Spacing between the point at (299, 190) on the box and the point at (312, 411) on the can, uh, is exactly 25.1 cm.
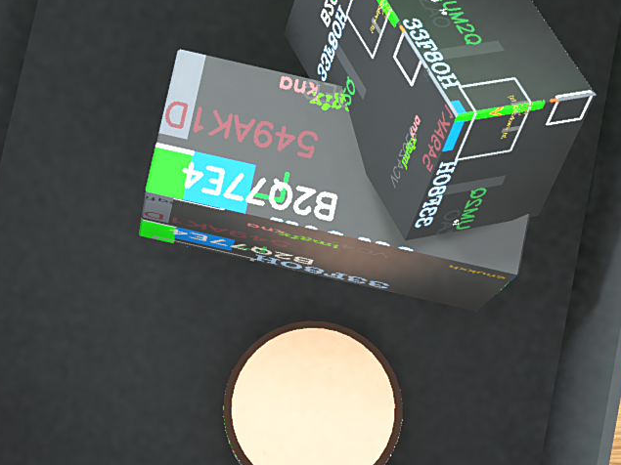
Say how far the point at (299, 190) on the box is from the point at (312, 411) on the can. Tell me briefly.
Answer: The stated value is 25.1 cm.
